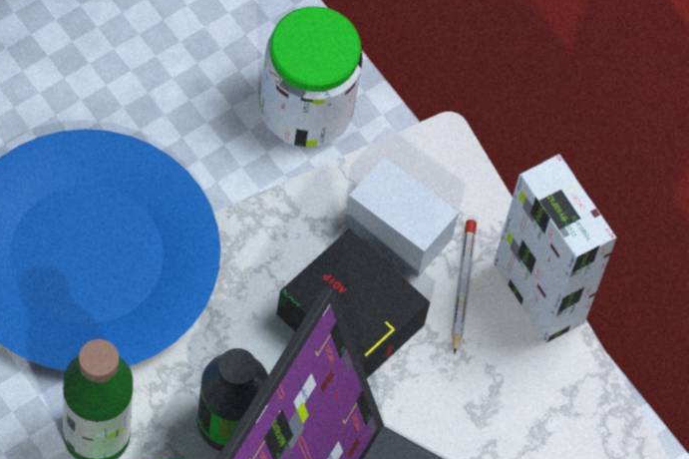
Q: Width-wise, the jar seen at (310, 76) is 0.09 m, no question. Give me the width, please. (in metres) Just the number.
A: 0.09
